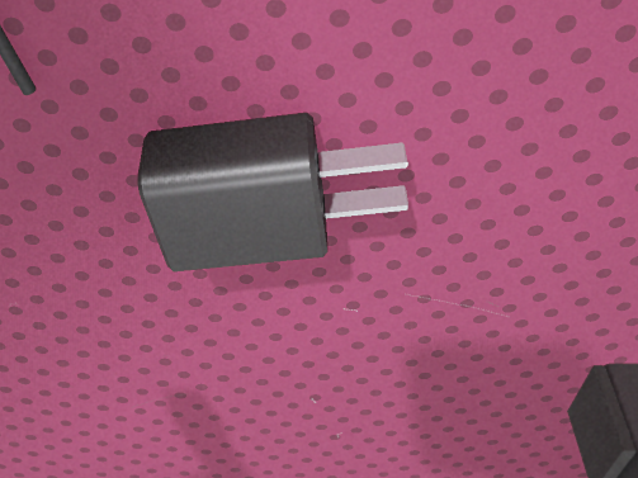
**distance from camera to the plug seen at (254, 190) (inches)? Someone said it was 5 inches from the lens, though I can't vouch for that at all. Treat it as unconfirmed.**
6.3 inches

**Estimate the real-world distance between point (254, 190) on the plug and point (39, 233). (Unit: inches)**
2.7 inches

